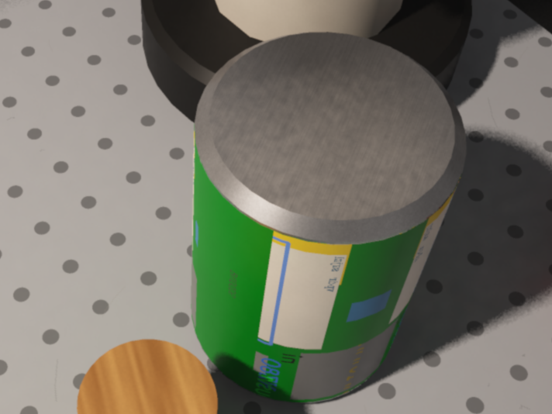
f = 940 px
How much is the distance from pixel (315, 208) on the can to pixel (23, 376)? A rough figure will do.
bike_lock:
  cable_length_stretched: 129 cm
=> About 14 cm.
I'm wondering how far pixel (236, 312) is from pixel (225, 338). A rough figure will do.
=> About 2 cm.
